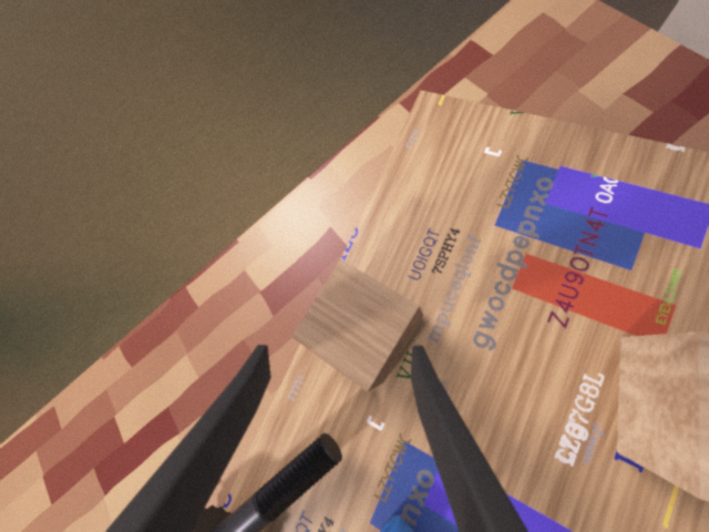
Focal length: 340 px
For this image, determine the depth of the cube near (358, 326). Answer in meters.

0.152 m

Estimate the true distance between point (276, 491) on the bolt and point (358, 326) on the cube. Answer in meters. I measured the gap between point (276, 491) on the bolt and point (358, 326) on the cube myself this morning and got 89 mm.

0.089 m

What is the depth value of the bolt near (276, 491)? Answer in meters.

0.159 m

